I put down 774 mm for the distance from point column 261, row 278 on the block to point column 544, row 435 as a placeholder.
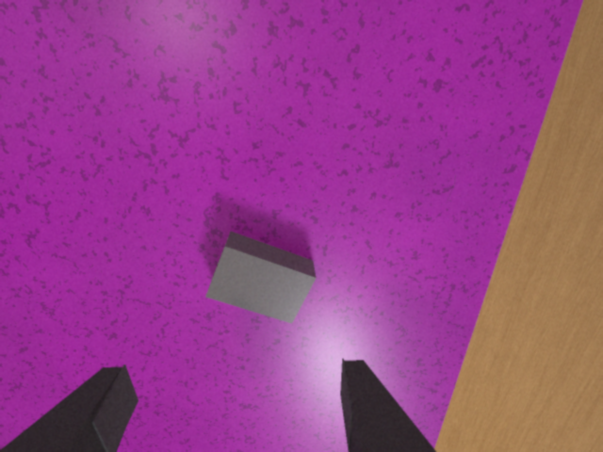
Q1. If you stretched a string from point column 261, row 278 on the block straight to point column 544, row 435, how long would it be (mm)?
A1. 1799

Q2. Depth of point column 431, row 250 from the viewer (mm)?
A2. 216

